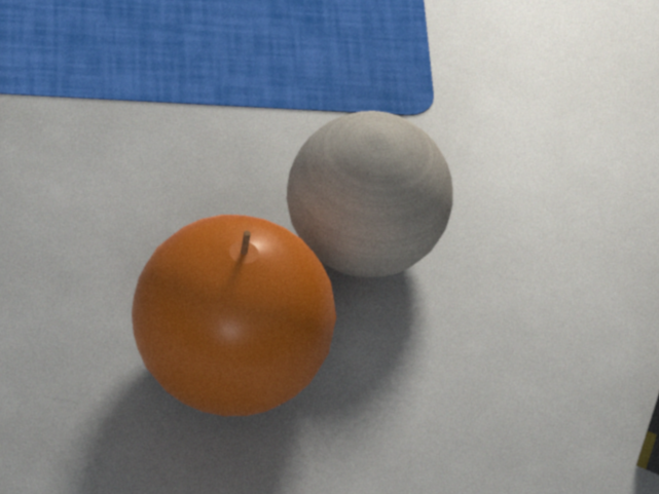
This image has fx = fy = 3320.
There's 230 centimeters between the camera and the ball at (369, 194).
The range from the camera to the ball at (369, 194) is 230 centimeters.
